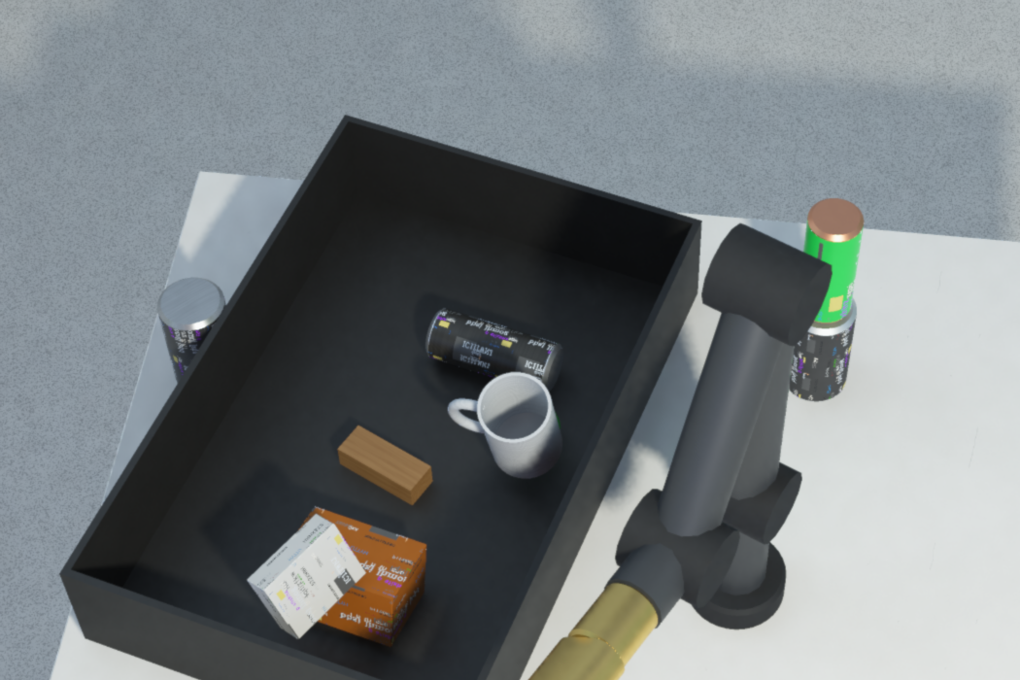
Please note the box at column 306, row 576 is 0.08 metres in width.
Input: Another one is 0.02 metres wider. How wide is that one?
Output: 0.1 metres
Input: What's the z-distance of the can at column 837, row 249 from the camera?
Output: 1.78 metres
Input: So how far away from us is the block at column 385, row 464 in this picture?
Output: 1.87 metres
